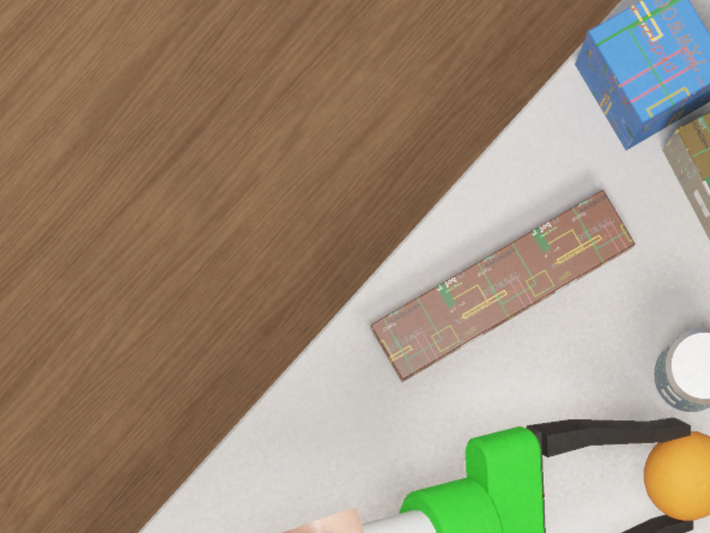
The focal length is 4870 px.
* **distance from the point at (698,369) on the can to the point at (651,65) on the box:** 22 centimetres
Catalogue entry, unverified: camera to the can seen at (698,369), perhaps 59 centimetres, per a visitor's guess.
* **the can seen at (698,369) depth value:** 334 centimetres
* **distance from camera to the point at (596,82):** 341 centimetres
